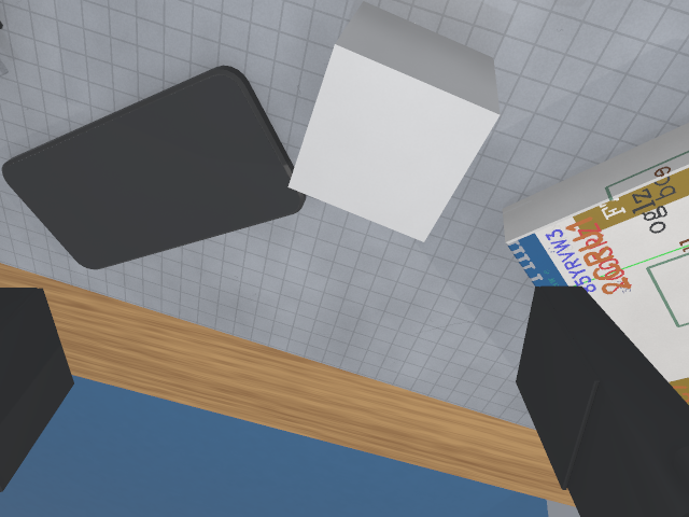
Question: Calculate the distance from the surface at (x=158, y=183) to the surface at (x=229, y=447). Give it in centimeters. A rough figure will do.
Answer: 213 centimeters.

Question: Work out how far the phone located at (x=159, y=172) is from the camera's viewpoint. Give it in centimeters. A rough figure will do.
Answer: 26 centimeters.

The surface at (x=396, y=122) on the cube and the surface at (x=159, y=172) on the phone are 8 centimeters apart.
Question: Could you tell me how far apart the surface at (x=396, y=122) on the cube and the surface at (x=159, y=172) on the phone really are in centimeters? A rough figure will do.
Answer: 8 centimeters.

